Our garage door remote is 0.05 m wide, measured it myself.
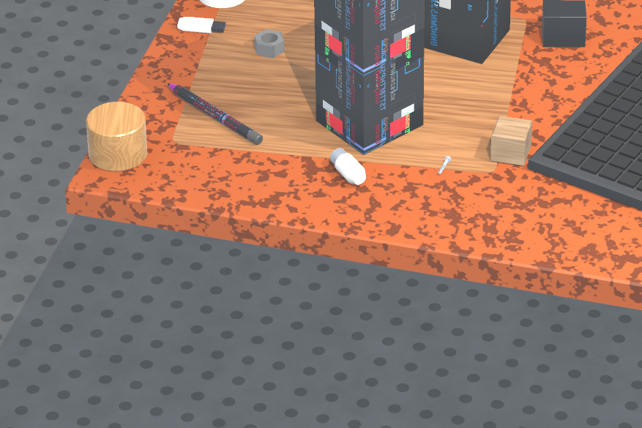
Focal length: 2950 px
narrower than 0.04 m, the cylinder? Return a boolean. False
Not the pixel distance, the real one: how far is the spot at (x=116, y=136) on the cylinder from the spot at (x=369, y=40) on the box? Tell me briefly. Around 0.24 m.
